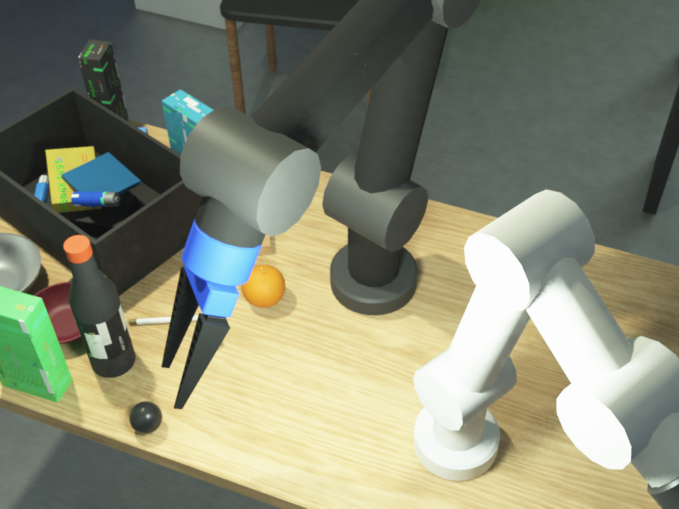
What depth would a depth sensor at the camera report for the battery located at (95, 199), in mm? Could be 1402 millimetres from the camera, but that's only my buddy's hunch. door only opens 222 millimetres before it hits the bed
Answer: 1346 millimetres
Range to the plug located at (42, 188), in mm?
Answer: 1447 millimetres
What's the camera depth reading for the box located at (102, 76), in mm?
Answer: 1475 millimetres
